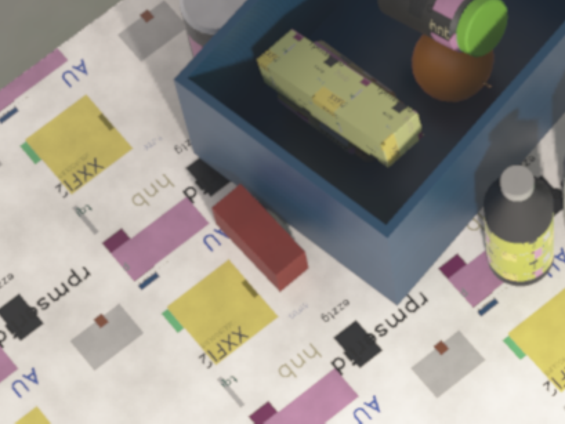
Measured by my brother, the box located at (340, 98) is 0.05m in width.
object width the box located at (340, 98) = 0.05m
